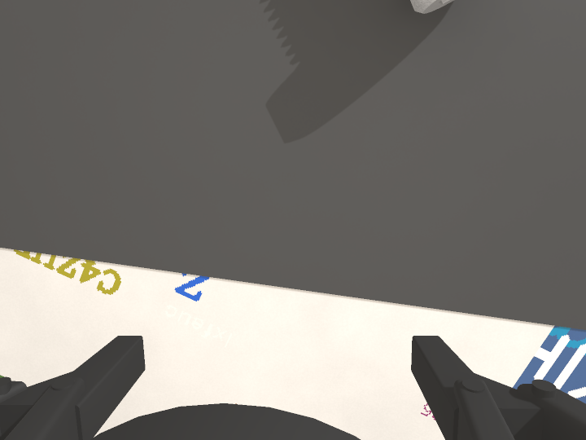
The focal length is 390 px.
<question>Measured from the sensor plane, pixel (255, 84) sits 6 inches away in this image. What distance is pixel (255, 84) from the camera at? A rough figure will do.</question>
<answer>6 inches</answer>
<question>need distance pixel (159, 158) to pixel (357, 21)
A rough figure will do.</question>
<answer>4 inches</answer>
